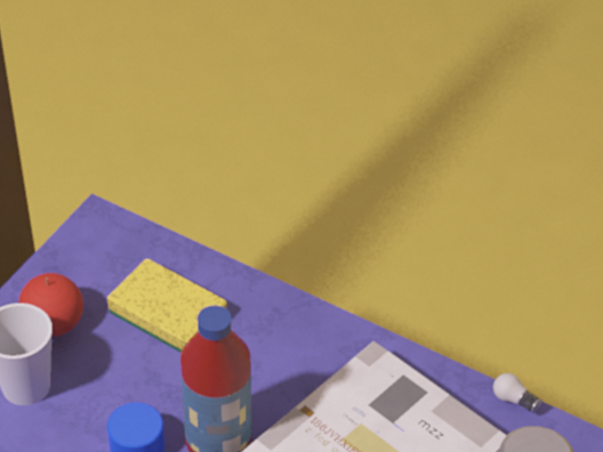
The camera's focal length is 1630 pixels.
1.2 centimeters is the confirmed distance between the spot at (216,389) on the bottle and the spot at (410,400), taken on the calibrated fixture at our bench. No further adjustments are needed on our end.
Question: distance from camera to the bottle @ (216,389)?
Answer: 146 centimeters

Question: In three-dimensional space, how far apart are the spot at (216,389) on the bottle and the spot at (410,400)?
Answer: That 1.2 centimeters doesn't fit this picture. I'd estimate 21 centimeters.

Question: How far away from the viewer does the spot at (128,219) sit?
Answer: 177 centimeters

